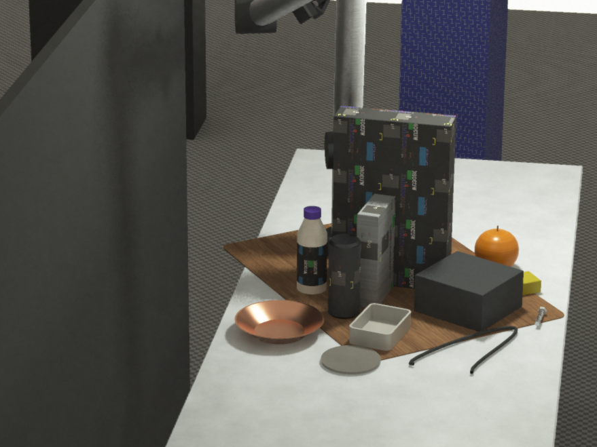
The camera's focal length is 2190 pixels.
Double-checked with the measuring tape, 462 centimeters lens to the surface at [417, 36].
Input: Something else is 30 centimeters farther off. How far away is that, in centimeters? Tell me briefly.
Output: It works out to 492 centimeters.
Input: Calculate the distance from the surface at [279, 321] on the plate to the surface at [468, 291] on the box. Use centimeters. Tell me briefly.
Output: I get 31 centimeters.
